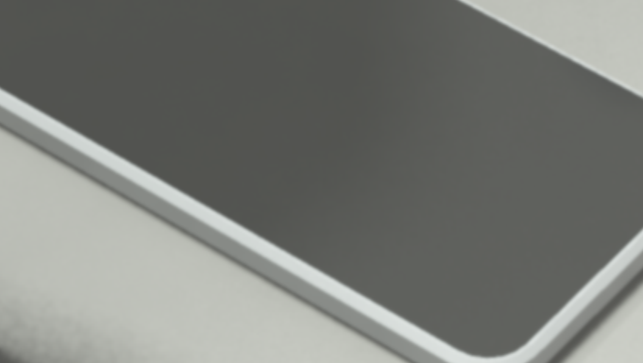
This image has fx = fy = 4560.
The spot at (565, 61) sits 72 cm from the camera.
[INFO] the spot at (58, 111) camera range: 71 cm
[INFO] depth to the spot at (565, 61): 72 cm
